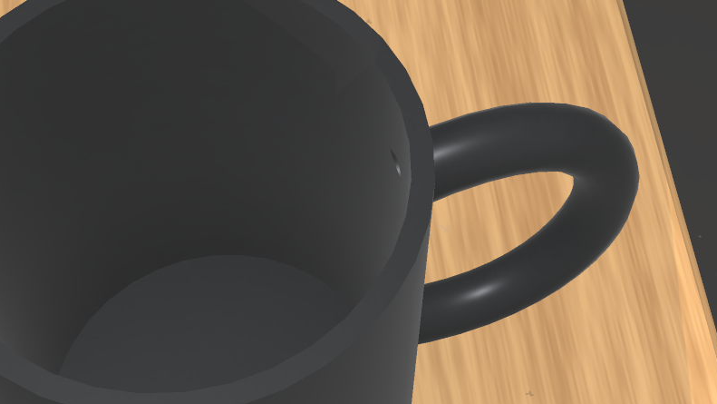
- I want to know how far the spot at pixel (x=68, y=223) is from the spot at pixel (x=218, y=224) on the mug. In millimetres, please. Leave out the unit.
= 33
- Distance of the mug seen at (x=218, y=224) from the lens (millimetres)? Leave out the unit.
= 262
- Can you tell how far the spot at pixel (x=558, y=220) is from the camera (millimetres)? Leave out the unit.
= 235
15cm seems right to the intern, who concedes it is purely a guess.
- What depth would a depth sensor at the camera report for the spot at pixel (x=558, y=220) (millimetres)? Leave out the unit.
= 235
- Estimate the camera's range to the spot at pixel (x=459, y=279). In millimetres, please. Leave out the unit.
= 247
